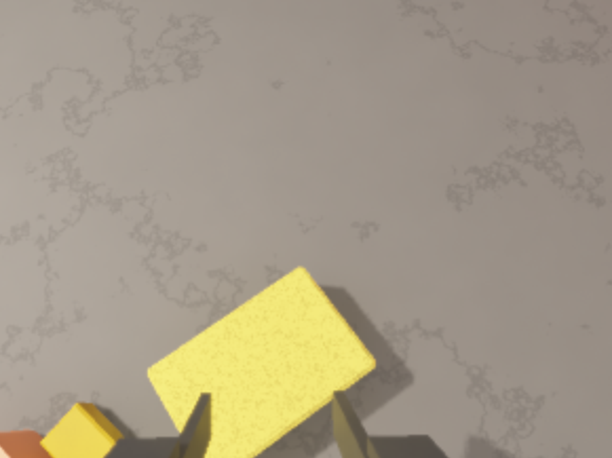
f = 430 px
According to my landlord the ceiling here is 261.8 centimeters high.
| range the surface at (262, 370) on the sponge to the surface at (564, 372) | 15.4 centimeters. |
